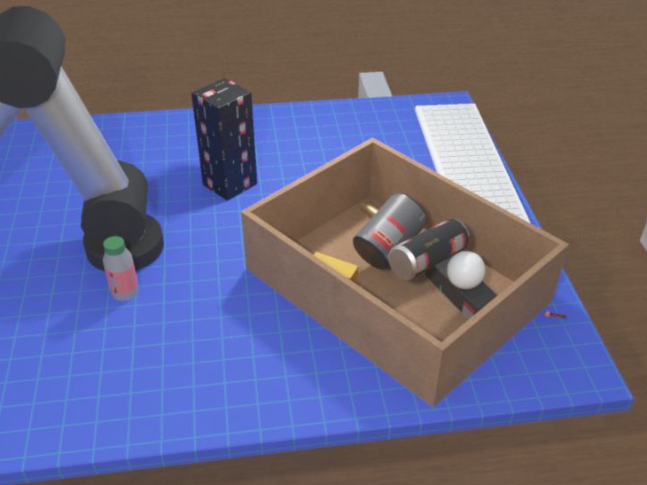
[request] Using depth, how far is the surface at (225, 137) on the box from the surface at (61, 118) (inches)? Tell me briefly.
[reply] Just about 12.1 inches.
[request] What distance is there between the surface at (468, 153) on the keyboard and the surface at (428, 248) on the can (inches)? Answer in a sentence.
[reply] They're about 17.8 inches apart.
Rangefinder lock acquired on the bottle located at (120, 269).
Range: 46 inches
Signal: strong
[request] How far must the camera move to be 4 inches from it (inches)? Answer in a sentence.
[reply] That comes to 42 inches.
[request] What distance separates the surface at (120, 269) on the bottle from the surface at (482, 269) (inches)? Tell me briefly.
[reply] 21.4 inches
